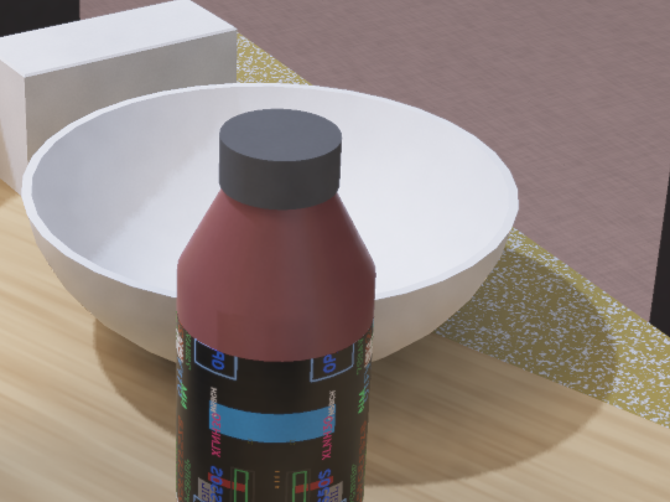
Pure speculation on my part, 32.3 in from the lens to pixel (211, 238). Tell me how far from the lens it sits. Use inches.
~18.4 in
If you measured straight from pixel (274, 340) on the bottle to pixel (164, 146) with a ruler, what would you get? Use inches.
~8.3 in
